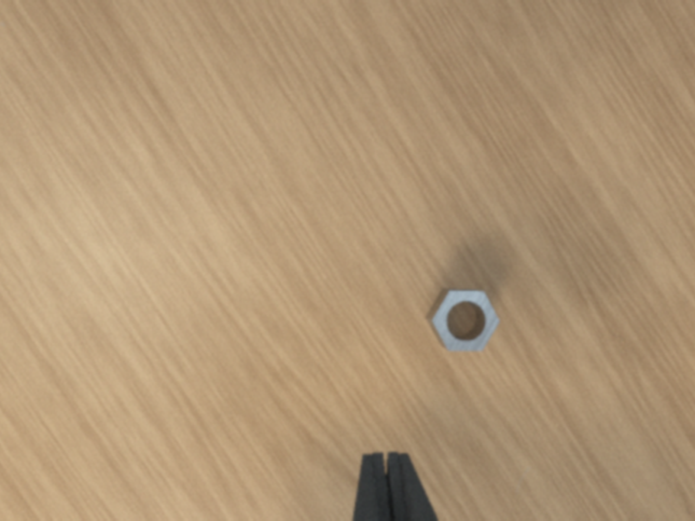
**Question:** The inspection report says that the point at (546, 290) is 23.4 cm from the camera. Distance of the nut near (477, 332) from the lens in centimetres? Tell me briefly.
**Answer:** 22.4 cm from the camera.

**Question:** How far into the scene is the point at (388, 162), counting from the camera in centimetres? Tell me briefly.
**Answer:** 22.8 cm.

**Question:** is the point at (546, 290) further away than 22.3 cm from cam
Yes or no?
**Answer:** yes

